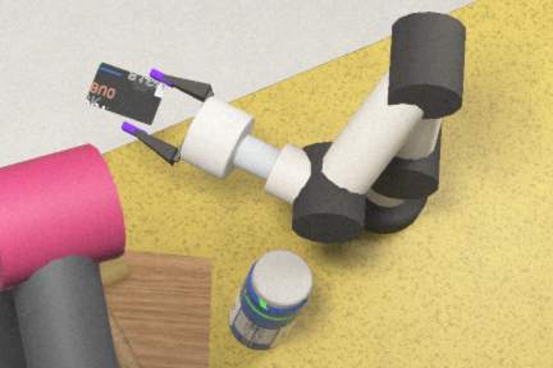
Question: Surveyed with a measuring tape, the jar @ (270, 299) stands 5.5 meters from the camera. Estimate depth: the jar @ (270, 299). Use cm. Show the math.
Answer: Depth ≈ 550.0 cm (given)
Answer: 550.0 cm
